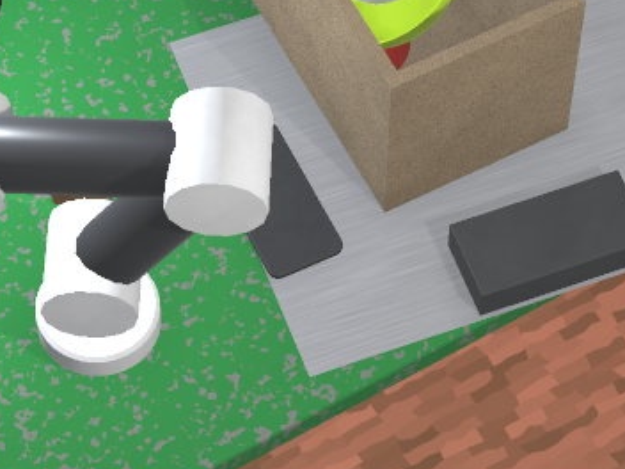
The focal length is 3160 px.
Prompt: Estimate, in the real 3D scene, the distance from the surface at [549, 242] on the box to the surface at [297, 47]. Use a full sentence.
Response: The segment joining the surface at [549, 242] on the box and the surface at [297, 47] has a length of 0.3 metres.

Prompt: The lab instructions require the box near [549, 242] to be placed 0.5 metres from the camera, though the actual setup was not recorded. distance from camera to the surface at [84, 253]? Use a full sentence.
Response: Along the camera's viewing axis, the surface at [84, 253] is 2.8 metres out.

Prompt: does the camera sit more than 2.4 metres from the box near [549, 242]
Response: yes

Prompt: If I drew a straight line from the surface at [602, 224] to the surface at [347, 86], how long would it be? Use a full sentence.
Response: Measured in 3D, the distance from the surface at [602, 224] to the surface at [347, 86] is 0.3 metres.

